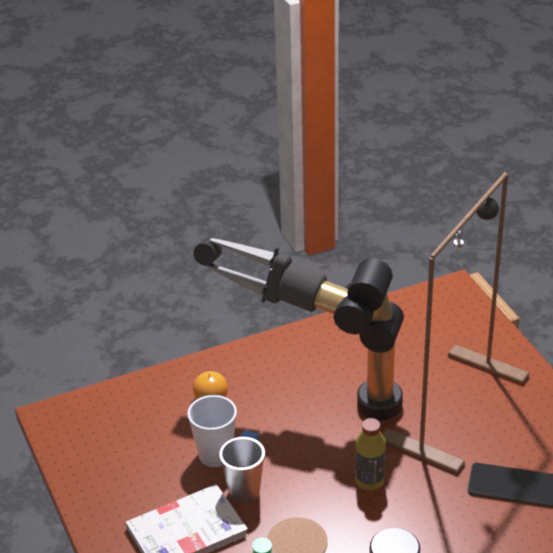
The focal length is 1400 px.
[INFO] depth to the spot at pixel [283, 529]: 7.9 feet.
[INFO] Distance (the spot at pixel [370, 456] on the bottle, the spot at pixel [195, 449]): 1.1 feet.
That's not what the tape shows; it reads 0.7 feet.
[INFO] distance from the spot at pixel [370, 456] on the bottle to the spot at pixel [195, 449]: 0.7 feet.
